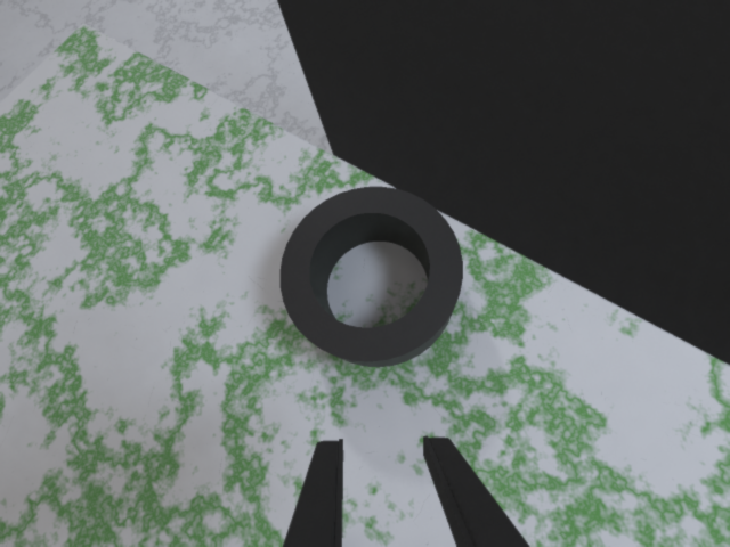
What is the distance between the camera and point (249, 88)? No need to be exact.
125 centimetres from the camera.
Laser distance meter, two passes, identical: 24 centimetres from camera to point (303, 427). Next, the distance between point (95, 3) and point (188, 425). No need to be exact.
It comes to 196 centimetres.
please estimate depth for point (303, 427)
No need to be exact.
Based on your figure, 24 centimetres.
